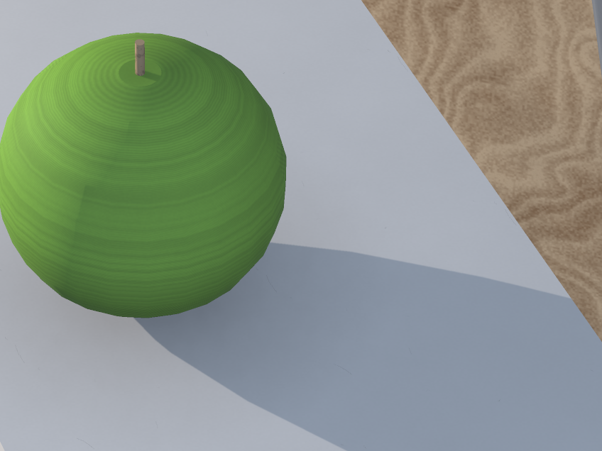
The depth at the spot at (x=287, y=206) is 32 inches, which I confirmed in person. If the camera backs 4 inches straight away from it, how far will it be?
It works out to 36 inches.
